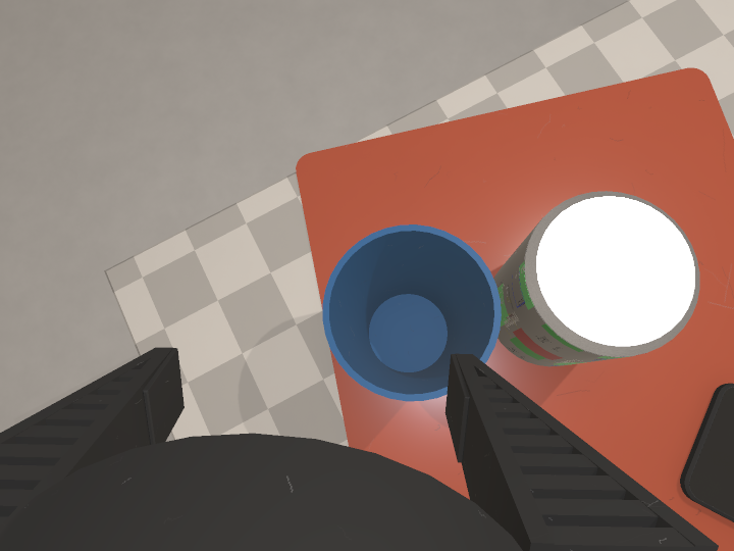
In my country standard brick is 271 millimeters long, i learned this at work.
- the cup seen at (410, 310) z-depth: 328 millimeters
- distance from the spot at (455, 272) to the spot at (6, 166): 1243 millimeters
